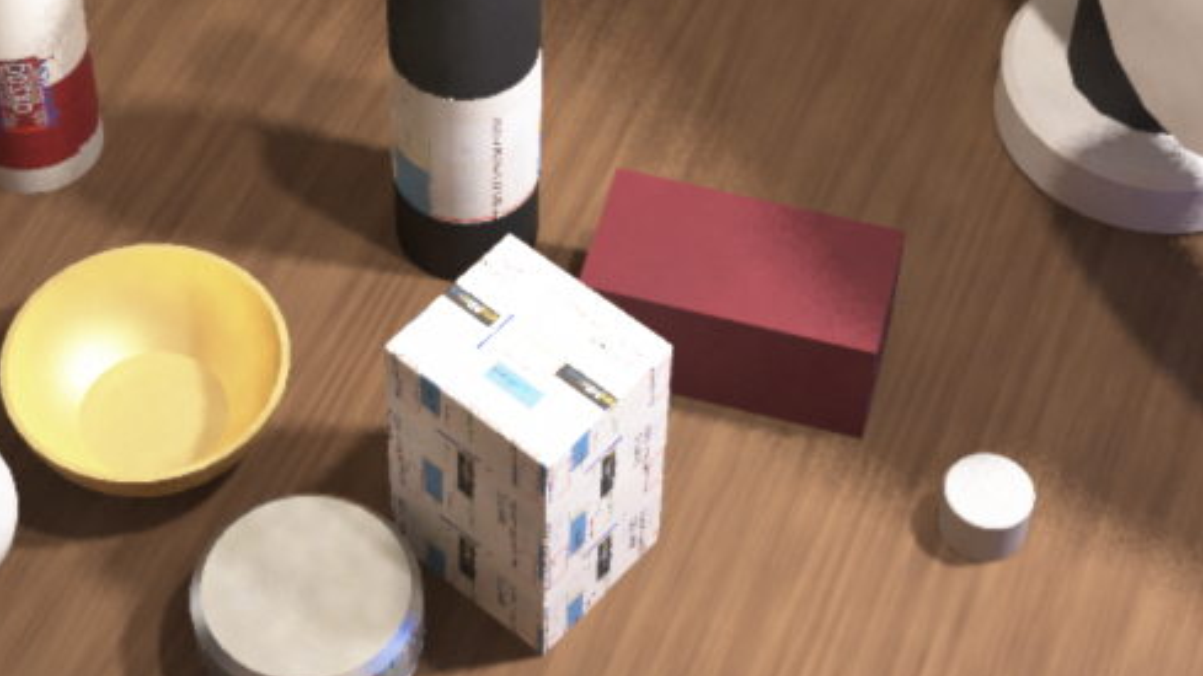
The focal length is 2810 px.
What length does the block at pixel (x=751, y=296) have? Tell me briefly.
Looks like 118 mm.

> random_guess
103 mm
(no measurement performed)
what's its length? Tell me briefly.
118 mm end to end.

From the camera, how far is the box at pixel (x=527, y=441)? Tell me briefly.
Somewhere near 956 mm.

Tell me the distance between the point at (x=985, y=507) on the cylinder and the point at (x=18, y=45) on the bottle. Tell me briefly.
Looks like 418 mm.

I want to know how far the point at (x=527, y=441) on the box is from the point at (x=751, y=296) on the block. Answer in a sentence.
They're about 158 mm apart.

